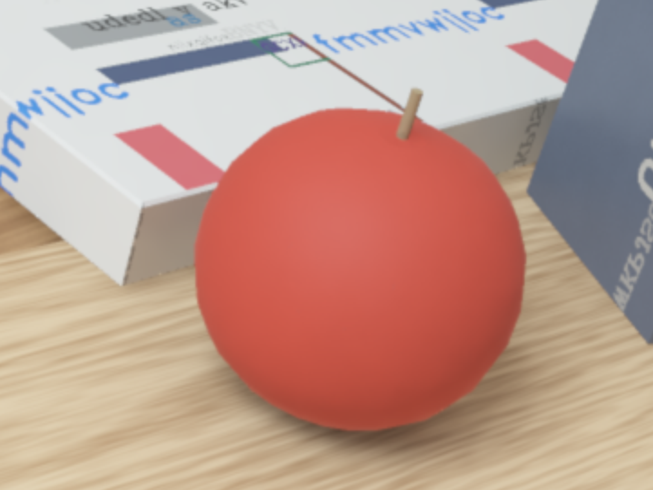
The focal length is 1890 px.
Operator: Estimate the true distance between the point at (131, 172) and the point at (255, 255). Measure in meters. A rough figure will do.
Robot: 0.06 meters.
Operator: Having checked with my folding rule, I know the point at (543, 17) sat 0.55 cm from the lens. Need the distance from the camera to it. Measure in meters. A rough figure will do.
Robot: 0.55 cm can't be right. It looks like about 0.55 meters.
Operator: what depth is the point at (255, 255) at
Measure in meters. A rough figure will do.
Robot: 0.35 meters.
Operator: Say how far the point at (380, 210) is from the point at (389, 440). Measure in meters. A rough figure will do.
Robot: 0.06 meters.
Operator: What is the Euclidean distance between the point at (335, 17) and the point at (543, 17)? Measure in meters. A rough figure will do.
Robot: 0.07 meters.
